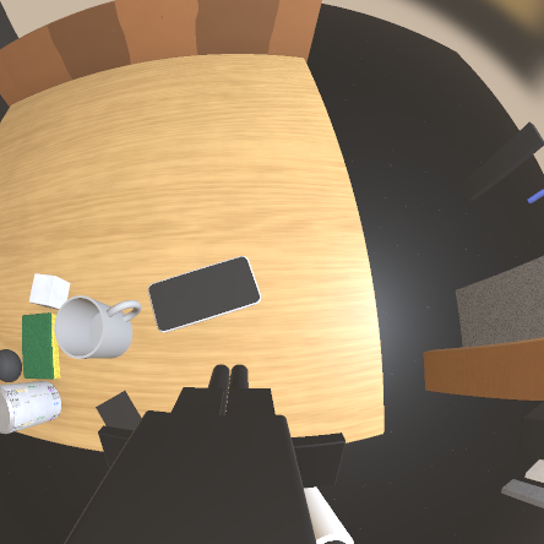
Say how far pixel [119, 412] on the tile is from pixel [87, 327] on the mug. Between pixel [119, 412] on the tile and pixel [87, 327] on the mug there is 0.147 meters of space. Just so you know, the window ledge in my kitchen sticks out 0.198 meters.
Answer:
0.147 meters
